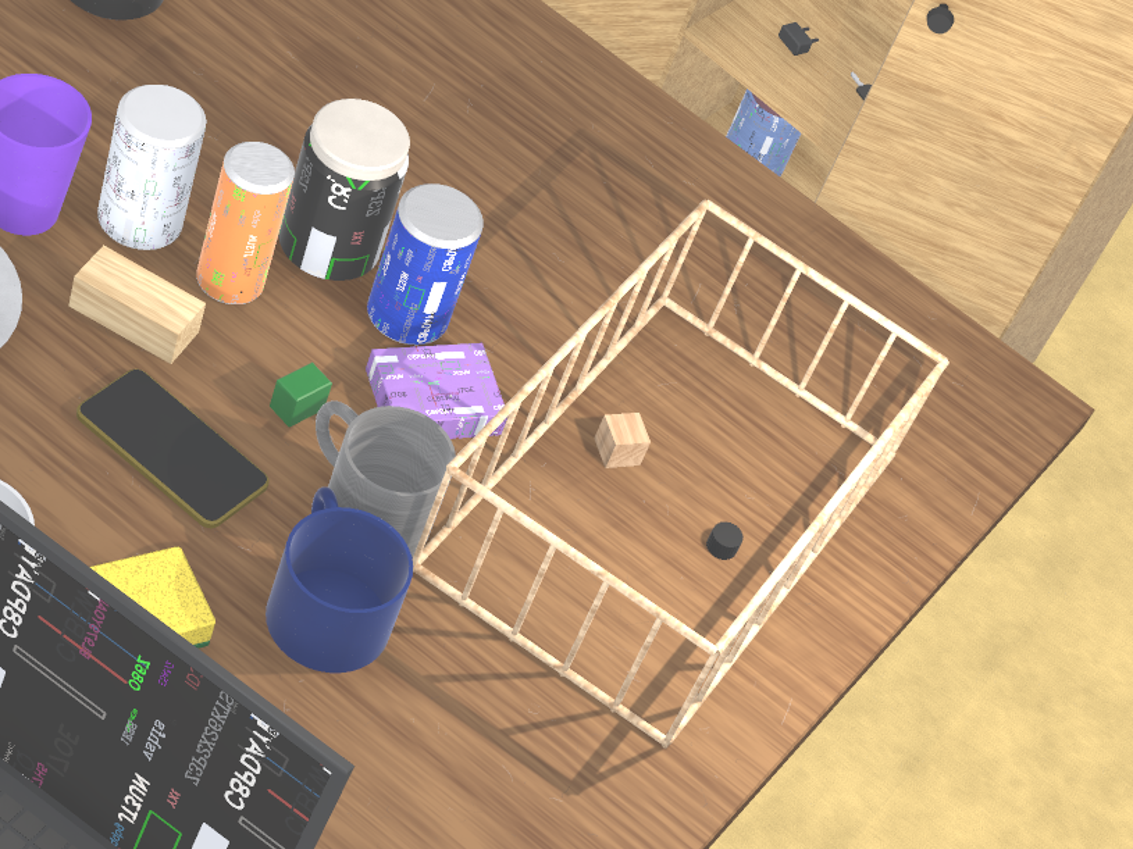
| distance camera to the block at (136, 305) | 2.01 meters |
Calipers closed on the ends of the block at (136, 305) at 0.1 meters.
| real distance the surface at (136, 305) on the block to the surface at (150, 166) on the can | 0.11 meters |
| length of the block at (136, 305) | 0.1 meters |
